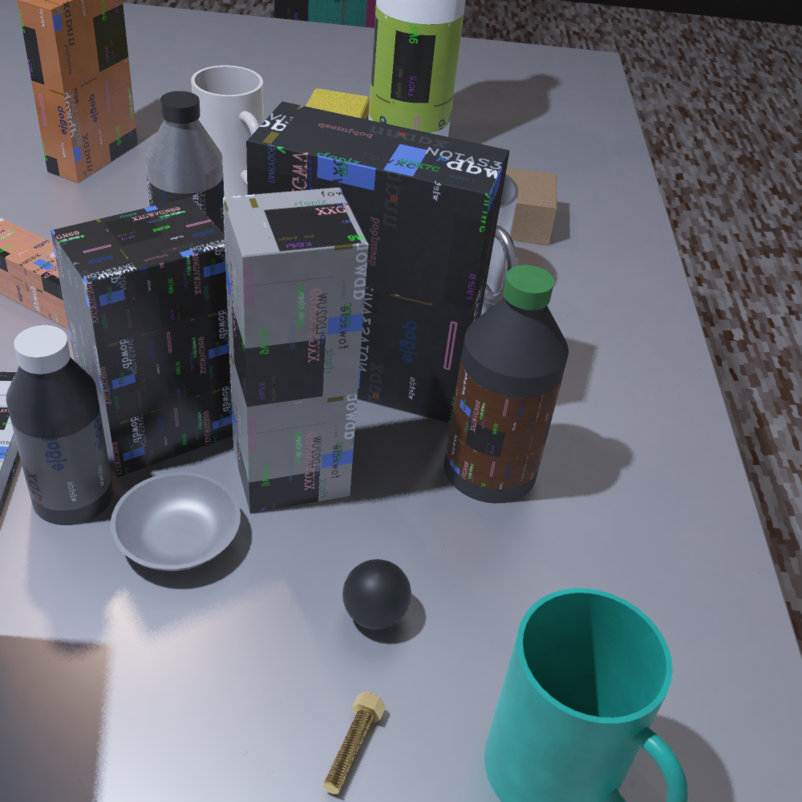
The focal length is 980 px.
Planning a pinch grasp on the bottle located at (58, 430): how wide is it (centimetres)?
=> Approx. 5.2 centimetres.
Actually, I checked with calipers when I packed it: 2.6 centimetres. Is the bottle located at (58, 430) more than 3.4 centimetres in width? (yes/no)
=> No.
